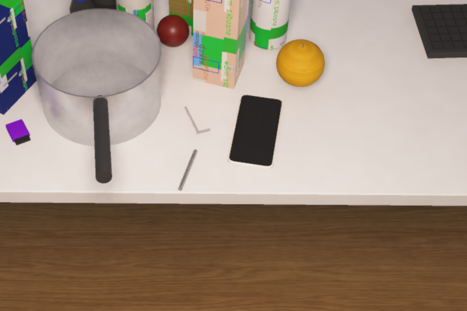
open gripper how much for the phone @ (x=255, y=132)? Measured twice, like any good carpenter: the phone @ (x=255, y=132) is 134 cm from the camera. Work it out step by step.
Distance from the camera ≈ 134.0 cm (your figure)
Edges: (233, 128), (277, 135)
Size in pixels = √((277 - 233)² + (135 - 128)²) = 45 px
Focal length ≈ 840 px
Actual size = distance from the camera · size in pixels / focal length = 134.0 · 45 / 840 = 7.2 cm
